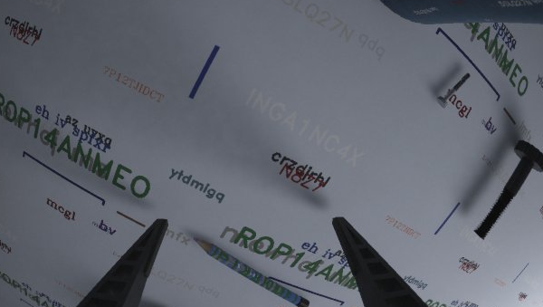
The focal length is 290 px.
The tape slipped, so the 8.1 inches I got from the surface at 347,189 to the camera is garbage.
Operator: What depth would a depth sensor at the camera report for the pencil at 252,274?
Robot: about 6.8 inches
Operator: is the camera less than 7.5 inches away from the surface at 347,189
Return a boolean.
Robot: true
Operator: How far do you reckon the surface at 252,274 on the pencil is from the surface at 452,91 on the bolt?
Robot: about 6.5 inches
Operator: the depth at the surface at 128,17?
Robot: about 4.7 inches
